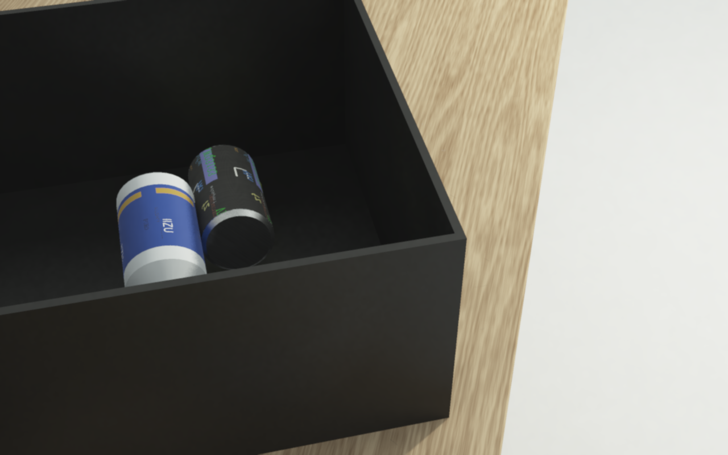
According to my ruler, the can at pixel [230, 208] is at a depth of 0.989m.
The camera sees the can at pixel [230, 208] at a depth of 0.989m.
